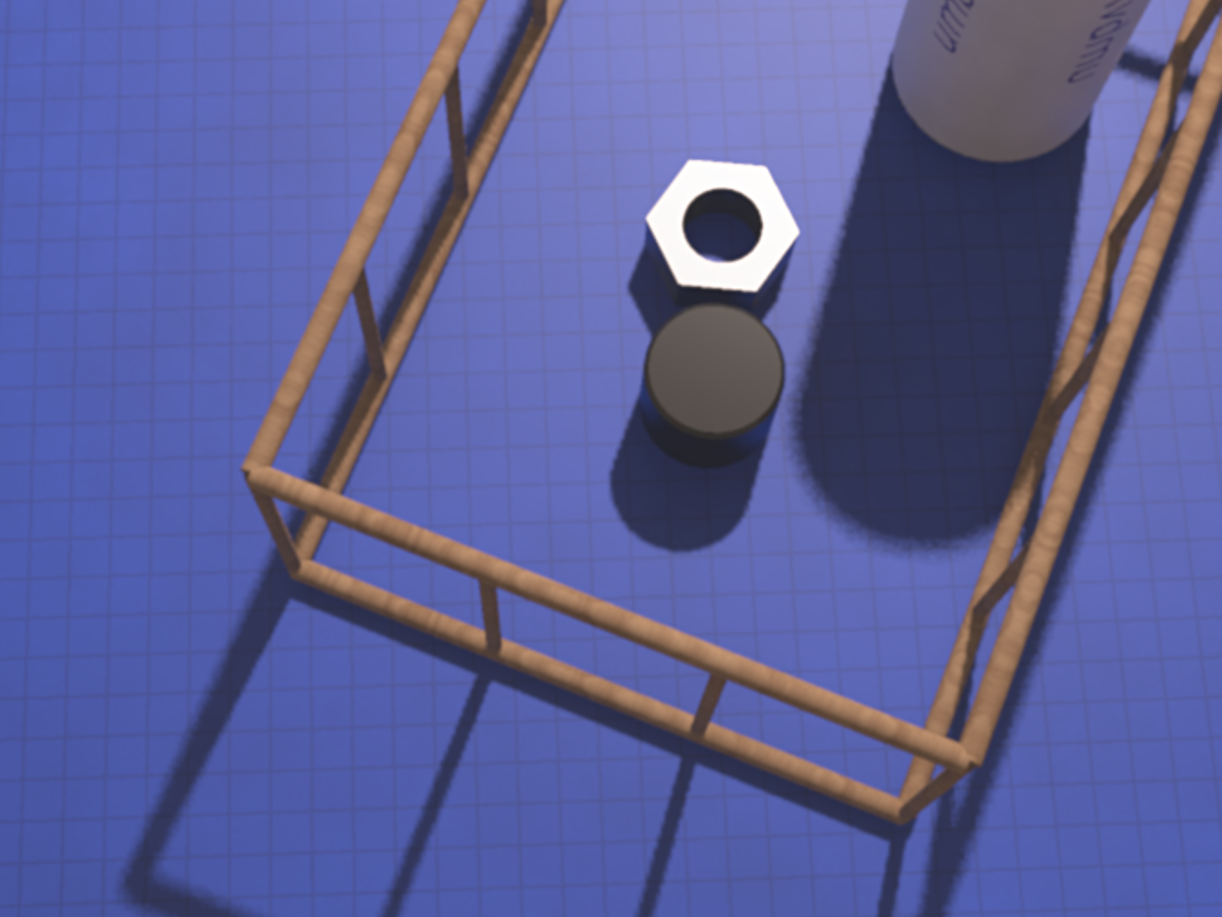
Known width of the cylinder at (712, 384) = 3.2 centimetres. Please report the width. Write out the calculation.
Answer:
Real size = 3.2 cm (as stated)
There's nothing to calculate: the width is 3.2 cm.
